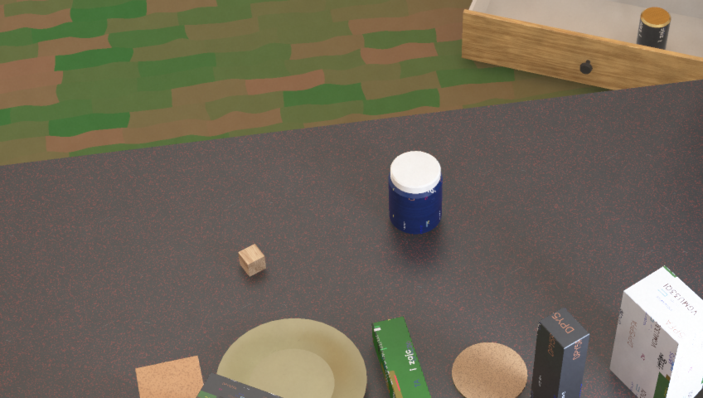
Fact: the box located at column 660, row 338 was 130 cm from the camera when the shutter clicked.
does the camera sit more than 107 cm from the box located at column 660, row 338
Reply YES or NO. YES
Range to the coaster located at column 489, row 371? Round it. 141 cm
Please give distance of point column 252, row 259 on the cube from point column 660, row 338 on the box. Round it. 43 cm
